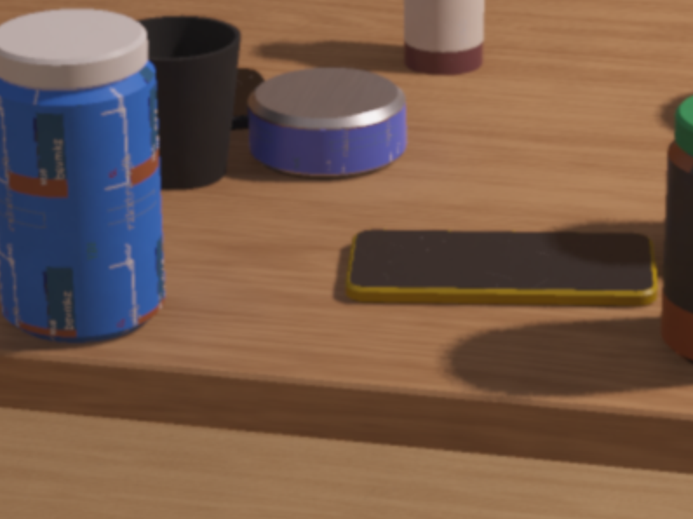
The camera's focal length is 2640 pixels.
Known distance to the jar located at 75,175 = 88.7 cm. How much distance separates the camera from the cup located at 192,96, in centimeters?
101.9 cm.
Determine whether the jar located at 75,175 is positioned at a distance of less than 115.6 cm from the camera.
Yes.
